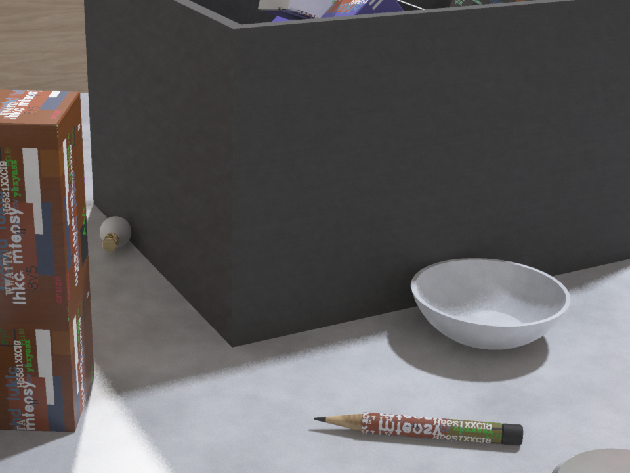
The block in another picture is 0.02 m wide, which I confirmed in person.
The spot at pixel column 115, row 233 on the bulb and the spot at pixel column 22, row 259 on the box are 0.28 m apart.
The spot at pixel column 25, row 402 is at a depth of 0.65 m.
